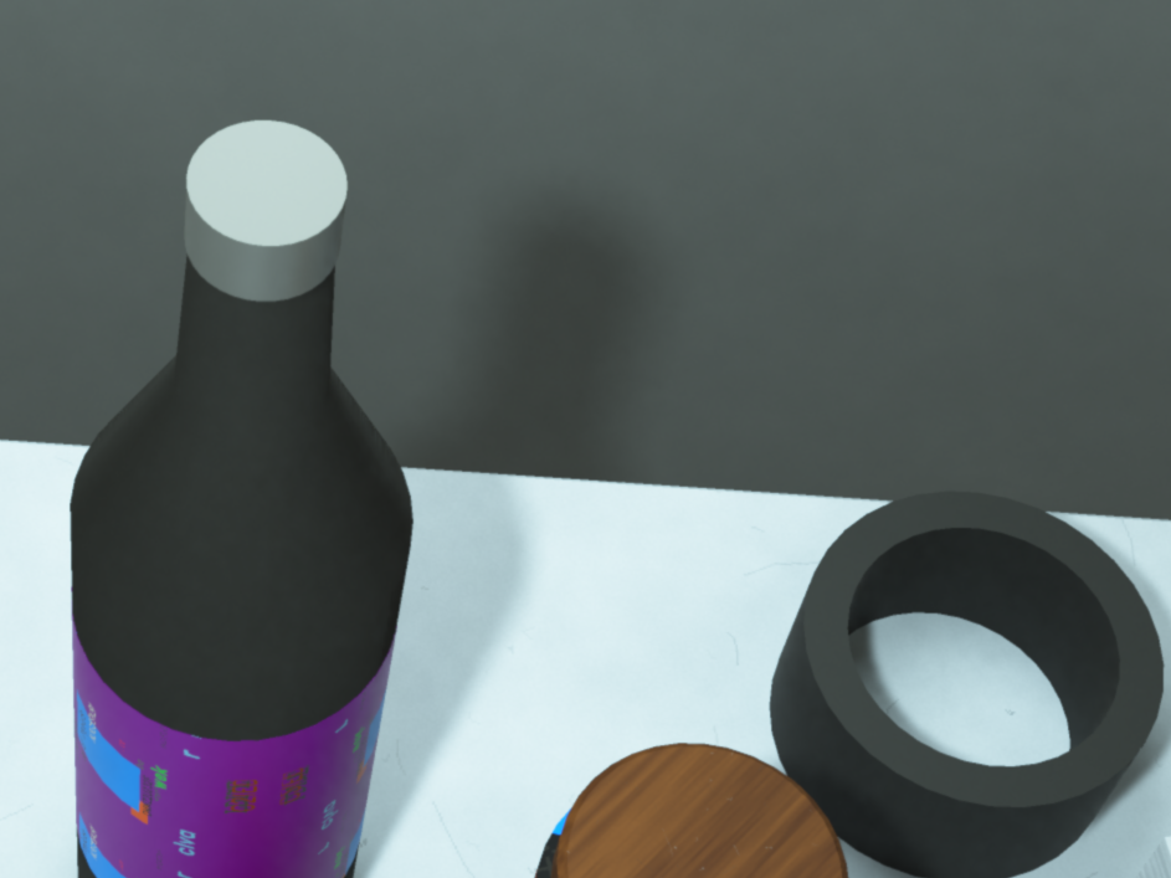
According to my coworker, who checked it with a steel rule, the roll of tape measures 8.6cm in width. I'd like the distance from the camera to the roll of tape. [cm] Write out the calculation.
True span = 8.6 cm, as given
Opposite edges: (800, 606), (1126, 769)
Span in pixels = sqrt((1126 - 800)^2 + (769 - 606)^2) = 364 px
Focal length: about 2790 px
Distance = focal length * true span / span in pixels = 2790 * 8.6 / 364 = 65.9 cm
